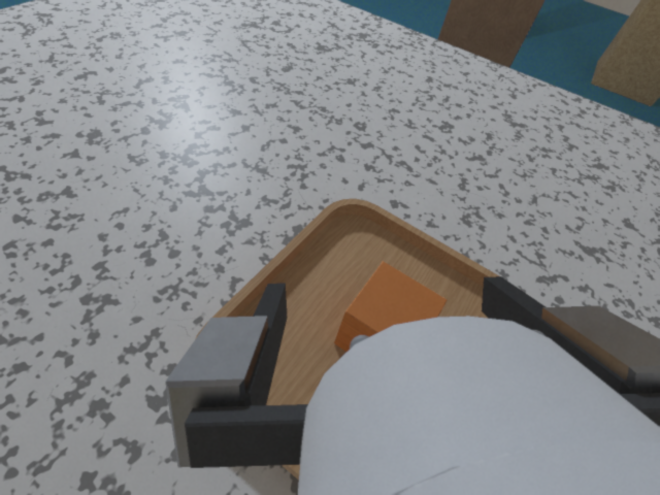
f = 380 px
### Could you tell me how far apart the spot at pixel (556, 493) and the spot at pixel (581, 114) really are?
About 573 mm, straight-line.

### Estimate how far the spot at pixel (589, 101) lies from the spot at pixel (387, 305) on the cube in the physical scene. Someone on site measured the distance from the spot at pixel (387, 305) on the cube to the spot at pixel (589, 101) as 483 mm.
I'll go with the given 483 mm.

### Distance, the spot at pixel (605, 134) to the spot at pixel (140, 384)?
Straight line: 549 mm.

